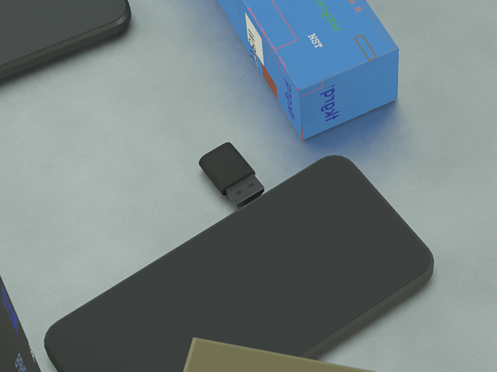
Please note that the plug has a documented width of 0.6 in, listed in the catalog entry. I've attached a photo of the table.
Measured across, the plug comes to 0.6 in.
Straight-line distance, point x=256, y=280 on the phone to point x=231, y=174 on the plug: 1.9 in.
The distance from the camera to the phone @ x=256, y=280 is 21.7 in.
